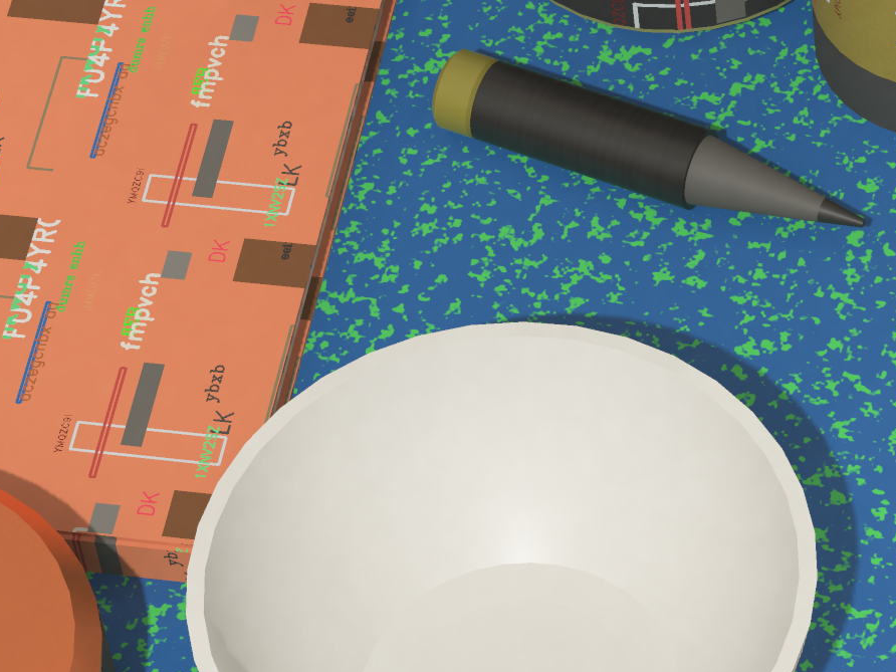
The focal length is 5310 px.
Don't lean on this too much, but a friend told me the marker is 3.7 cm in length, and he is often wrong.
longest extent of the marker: 8.5 cm
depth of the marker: 97.6 cm
